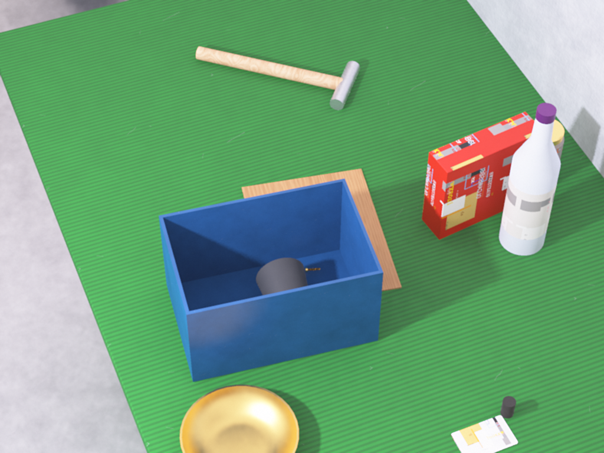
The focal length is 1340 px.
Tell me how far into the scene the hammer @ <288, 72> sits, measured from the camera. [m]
2.51 m

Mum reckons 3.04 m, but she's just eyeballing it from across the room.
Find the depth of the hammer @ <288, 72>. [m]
2.51 m

